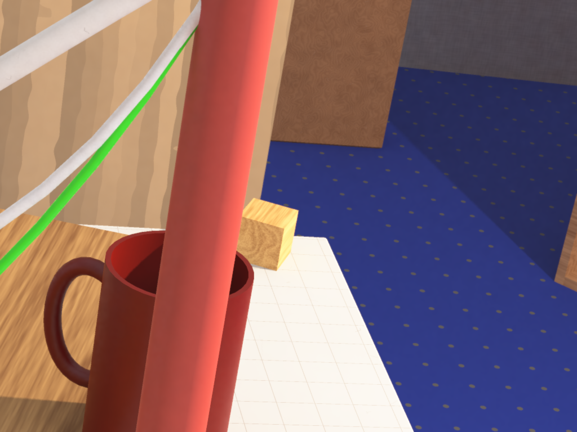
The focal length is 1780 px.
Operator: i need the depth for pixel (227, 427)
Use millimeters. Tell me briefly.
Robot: It's roughly 961 millimeters from the lens.
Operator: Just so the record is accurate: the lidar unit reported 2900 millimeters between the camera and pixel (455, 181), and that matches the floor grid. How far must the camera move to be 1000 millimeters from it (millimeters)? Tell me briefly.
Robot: Going by the figure you gave, it's 1900 millimeters.
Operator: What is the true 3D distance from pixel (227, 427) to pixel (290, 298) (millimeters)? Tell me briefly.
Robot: Straight line: 197 millimeters.
